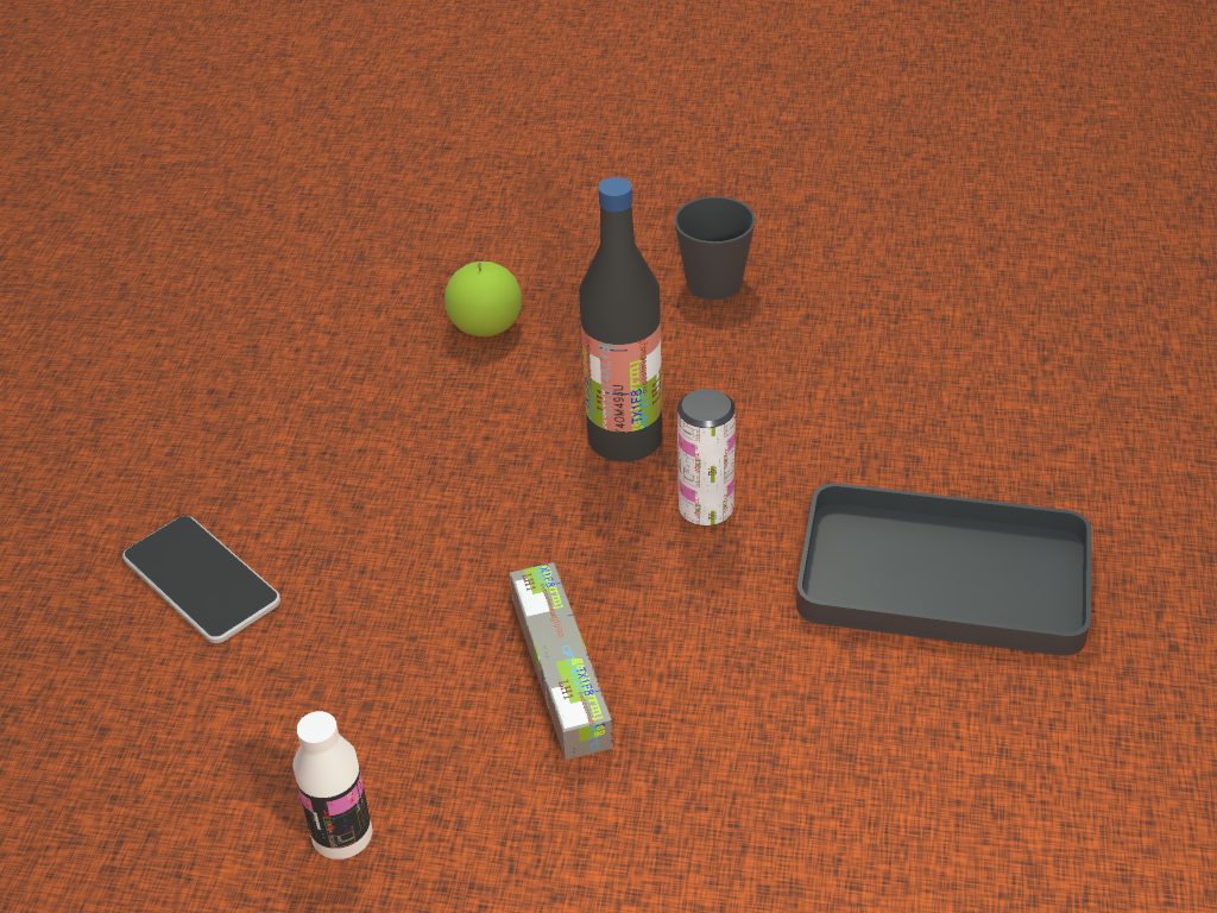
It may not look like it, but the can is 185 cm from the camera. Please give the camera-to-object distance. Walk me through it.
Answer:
Distance from the camera ~ 185.0 cm (your figure)
There's nothing to calculate: the depth is 185.0 cm.
